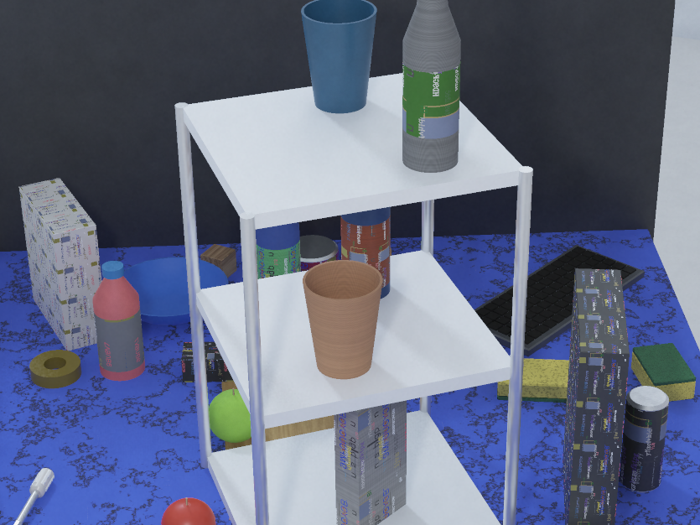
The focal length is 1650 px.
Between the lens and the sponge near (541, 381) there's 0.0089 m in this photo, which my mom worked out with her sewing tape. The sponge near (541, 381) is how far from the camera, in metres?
Roughly 2.28 m. The 0.0089 m figure must have the wrong number or unit.
